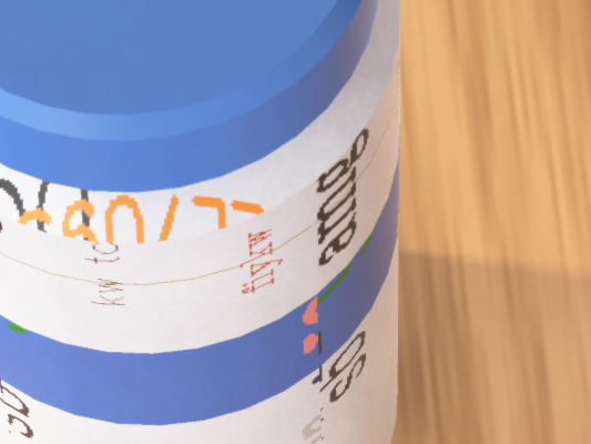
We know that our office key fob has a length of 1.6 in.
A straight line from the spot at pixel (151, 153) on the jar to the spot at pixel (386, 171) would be 1.8 in long.
